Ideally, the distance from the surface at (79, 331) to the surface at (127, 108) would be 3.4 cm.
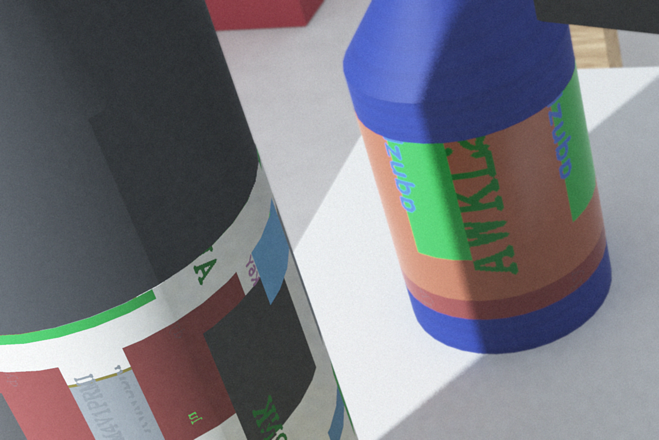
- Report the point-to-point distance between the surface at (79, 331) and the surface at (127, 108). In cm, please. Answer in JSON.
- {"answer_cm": 4.3}
